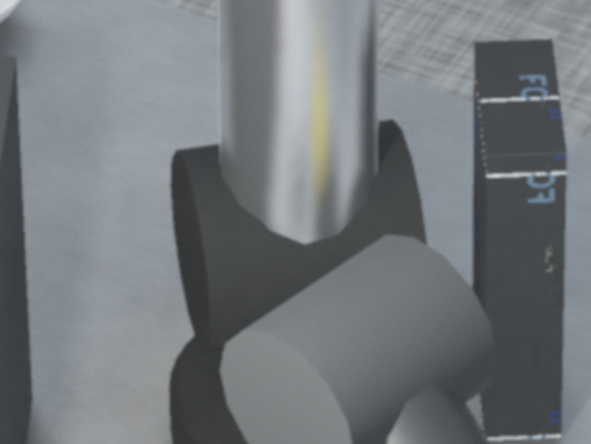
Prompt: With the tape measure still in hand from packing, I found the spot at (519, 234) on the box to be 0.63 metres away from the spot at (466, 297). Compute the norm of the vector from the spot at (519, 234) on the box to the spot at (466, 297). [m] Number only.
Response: 0.63

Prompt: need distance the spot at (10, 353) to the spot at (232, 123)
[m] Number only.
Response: 0.18

